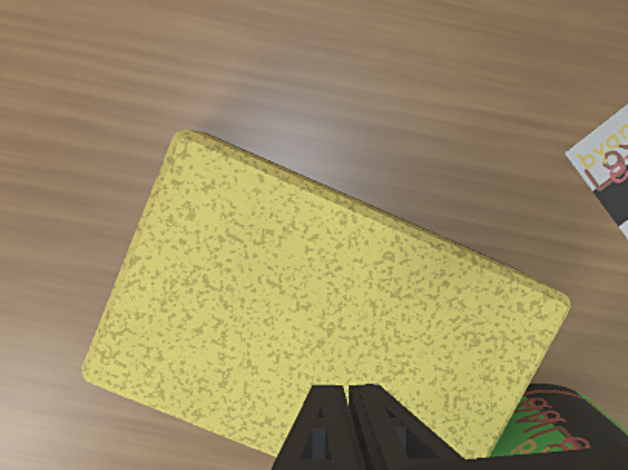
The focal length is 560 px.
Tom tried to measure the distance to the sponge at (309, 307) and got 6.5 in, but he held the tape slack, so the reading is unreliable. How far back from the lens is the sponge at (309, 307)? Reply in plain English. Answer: Somewhere near 5.3 in.
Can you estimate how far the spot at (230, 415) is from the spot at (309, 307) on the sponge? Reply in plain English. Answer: Around 1.3 in.
